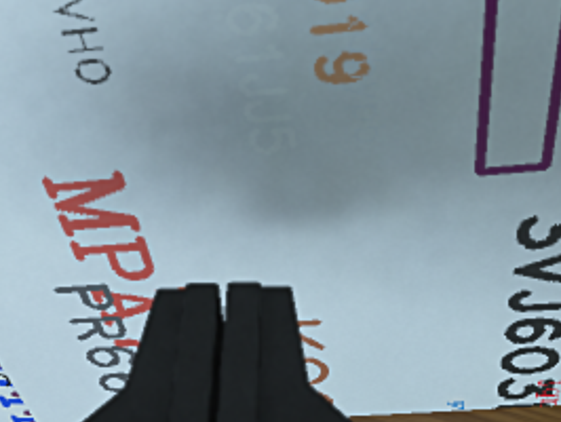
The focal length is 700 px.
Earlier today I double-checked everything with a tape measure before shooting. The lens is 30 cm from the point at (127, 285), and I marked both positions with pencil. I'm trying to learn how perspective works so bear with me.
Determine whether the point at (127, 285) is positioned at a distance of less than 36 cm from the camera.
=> yes
